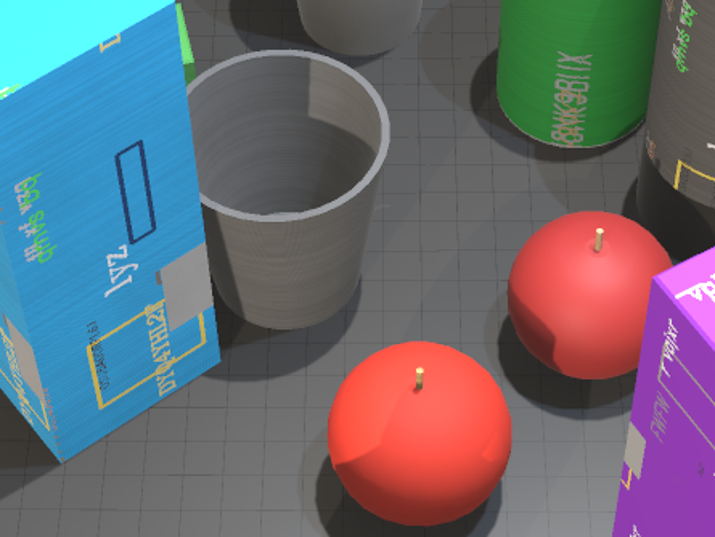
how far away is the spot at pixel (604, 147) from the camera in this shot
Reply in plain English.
The z-distance from the camera to the spot at pixel (604, 147) is 86.9 cm.

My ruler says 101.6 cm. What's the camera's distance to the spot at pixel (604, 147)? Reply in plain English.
The distance from the camera to the spot at pixel (604, 147) is 101.6 cm.

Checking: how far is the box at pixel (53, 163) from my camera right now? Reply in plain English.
The camera is separated from the box at pixel (53, 163) by 77 cm.

